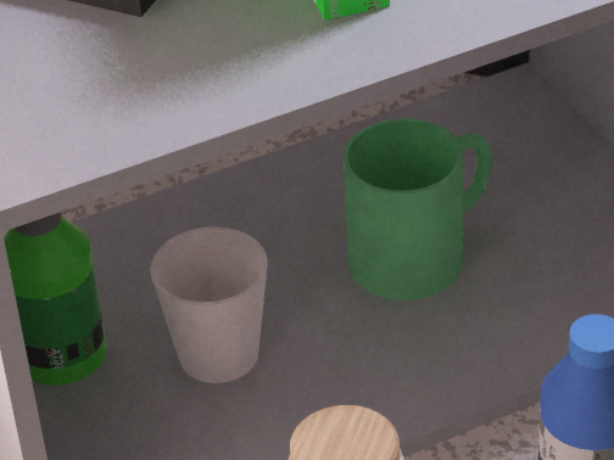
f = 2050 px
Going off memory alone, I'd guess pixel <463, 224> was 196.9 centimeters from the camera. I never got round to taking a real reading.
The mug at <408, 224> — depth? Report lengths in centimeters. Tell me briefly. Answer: 131.6 centimeters from the camera.
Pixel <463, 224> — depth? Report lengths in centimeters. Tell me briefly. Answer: Approximately 141.5 centimeters.
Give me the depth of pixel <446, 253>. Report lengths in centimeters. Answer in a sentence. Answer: I'd estimate 134.7 centimeters.
